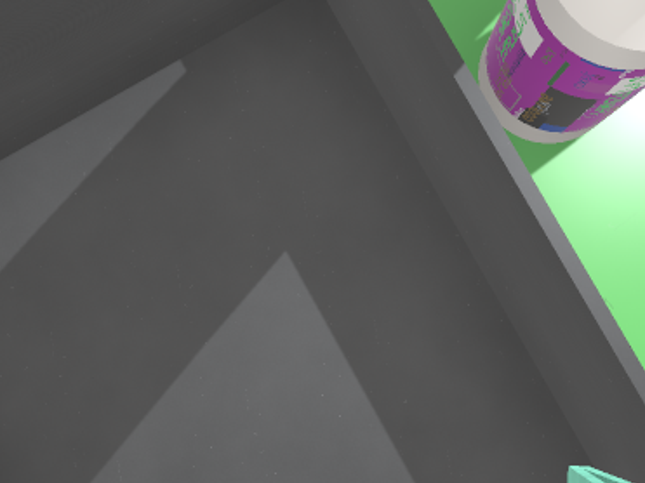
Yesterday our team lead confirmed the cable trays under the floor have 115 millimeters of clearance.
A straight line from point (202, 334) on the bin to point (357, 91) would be 121 millimeters long.
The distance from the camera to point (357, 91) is 266 millimeters.
